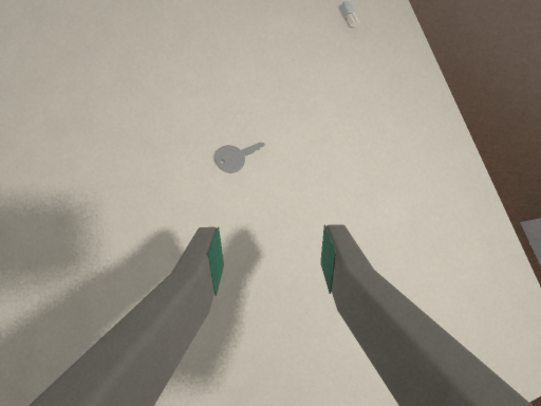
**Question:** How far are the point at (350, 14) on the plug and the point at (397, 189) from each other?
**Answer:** 9.9 inches.

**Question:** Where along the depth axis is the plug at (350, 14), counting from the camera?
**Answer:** 12.5 inches.

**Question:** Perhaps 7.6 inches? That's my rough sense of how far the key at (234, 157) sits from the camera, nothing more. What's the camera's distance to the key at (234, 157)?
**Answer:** 7.8 inches.

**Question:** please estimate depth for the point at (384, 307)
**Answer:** 2.7 inches.

